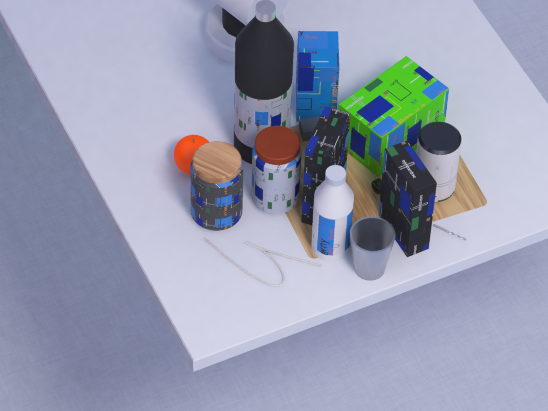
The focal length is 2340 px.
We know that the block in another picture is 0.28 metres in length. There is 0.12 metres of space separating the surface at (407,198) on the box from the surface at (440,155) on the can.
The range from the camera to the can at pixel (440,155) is 3.96 metres.
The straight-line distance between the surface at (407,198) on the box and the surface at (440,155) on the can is 0.12 metres.
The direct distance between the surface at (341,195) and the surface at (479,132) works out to 0.41 metres.
